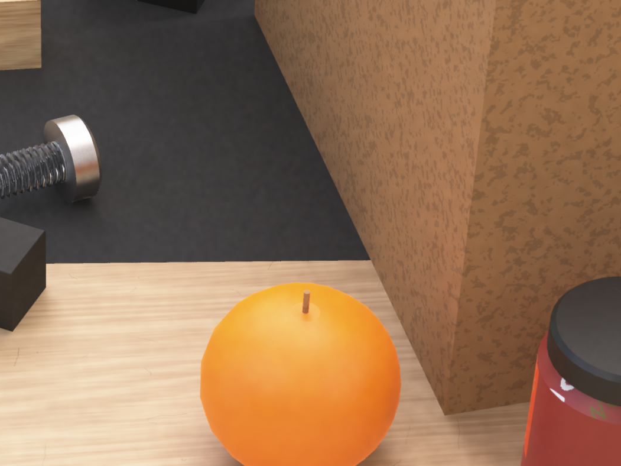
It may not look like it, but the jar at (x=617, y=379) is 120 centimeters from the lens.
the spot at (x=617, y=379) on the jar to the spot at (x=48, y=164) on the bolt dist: 40 centimeters.
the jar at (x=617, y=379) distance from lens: 120 centimeters.
